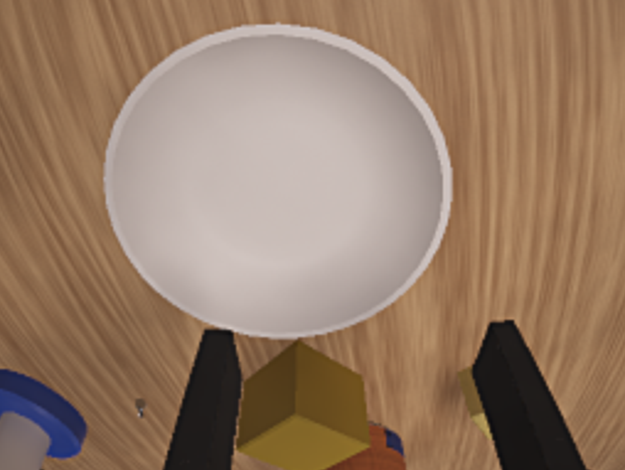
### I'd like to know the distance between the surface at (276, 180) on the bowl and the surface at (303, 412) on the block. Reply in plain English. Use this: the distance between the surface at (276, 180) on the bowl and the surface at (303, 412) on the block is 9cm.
That's given as 9cm.

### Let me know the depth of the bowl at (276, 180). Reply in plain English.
That's 13.9cm.

